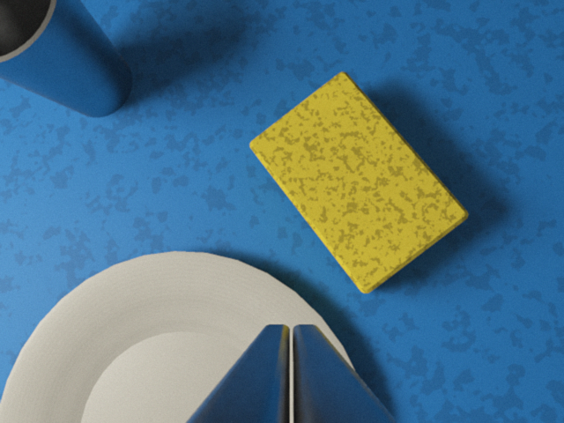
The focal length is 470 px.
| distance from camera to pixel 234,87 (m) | 0.326 |
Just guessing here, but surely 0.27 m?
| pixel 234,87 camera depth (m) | 0.326 |
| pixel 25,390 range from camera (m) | 0.299 |
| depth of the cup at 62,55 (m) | 0.255 |
